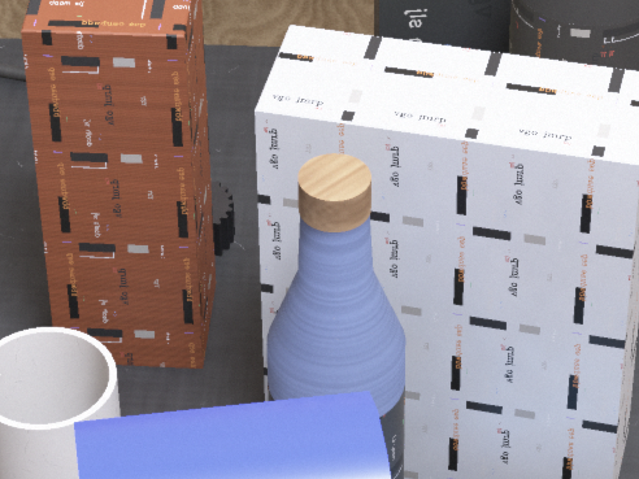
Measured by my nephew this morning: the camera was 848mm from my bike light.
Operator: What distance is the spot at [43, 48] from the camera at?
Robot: 1191mm
